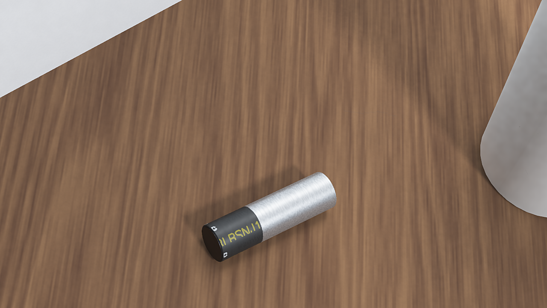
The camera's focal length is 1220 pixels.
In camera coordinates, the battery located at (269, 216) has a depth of 43 cm.
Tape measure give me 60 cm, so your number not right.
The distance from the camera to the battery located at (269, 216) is 60 cm.
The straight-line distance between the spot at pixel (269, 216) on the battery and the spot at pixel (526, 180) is 14 cm.
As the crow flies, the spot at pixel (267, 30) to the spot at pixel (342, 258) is 15 cm.
